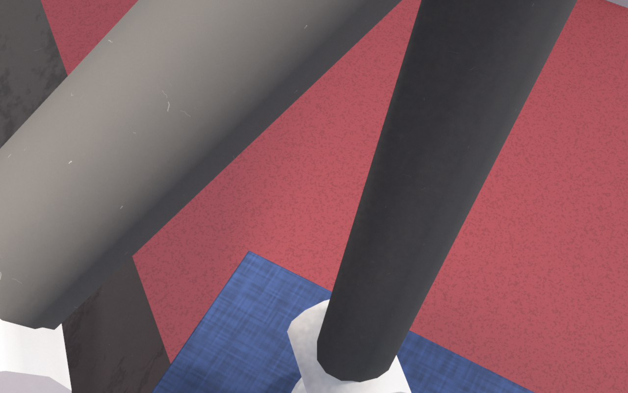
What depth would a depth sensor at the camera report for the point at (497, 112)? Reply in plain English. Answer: It's roughly 332 millimetres from the lens.
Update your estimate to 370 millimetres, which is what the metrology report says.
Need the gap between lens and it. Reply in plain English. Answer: From what you told me, 370 millimetres.
